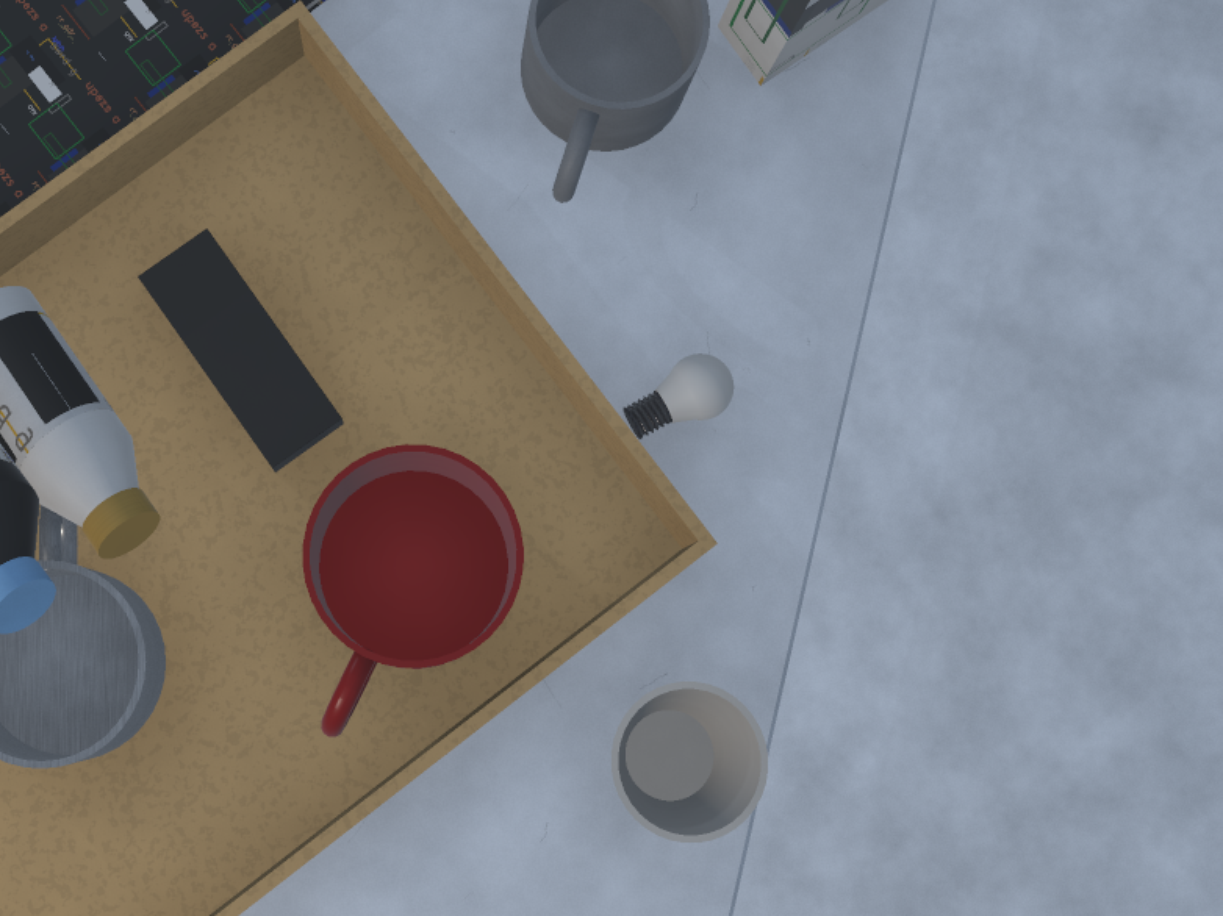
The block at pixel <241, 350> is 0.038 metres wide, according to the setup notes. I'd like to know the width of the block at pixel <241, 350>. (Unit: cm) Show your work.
Real size = 3.8 cm (from the question)
So the width is 3.8 cm.
